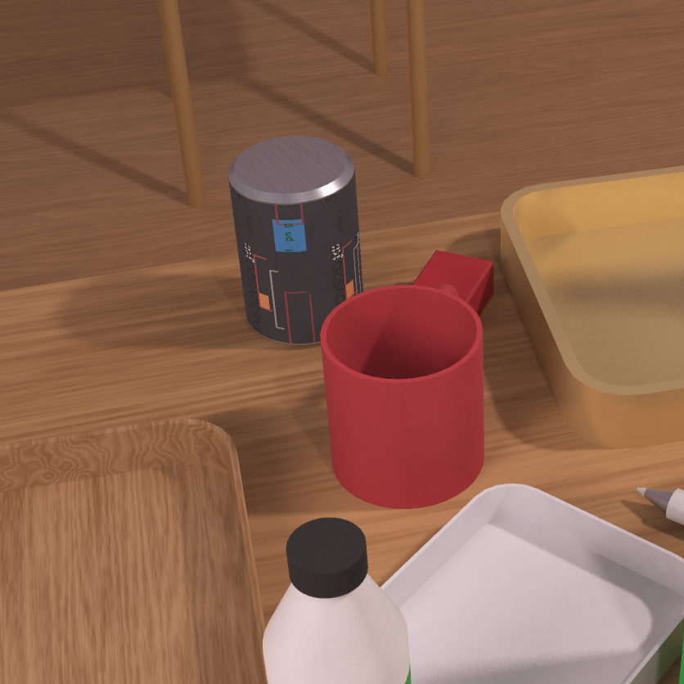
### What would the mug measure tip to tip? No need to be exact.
12 centimeters

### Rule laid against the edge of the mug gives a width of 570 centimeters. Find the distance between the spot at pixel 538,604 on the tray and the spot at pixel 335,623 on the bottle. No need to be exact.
21 centimeters

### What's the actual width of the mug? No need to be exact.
570 centimeters can't be right. It looks like about 8 centimeters.

